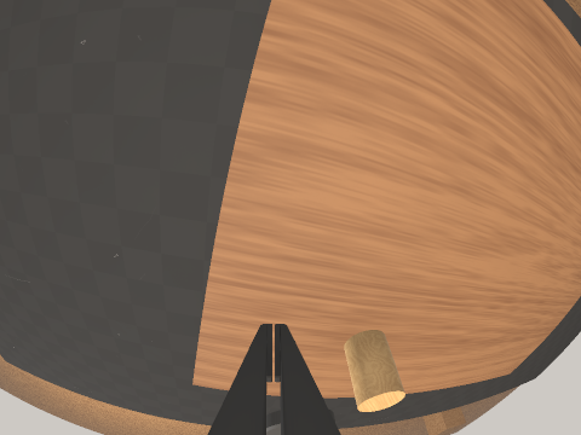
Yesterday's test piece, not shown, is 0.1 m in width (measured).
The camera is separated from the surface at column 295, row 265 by 0.16 m.
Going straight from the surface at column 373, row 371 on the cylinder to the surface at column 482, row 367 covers 0.26 m.
